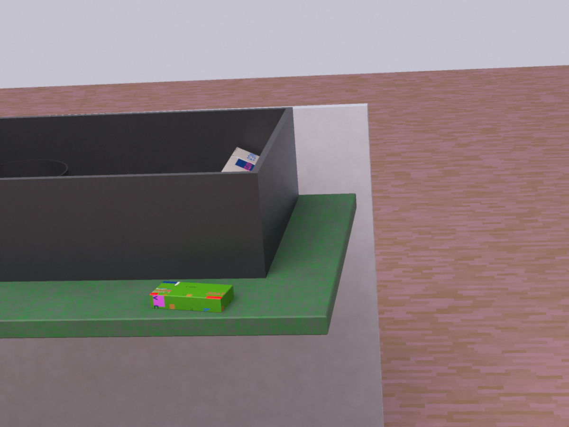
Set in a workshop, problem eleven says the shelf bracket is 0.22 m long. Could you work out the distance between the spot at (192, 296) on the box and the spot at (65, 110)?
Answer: 4.54 m
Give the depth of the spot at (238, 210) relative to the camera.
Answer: 1.9 m
